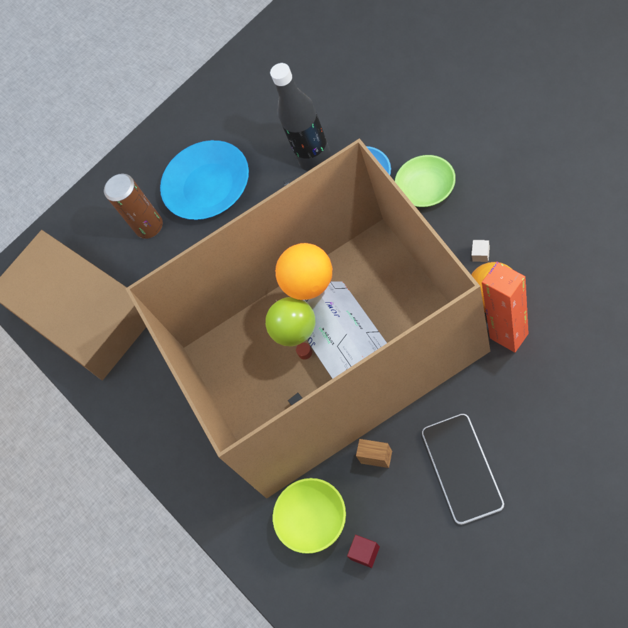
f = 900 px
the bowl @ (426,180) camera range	1.5m.
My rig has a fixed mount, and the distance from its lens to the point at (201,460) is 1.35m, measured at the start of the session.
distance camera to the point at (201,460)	1.35m.
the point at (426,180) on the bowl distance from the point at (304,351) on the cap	0.35m.
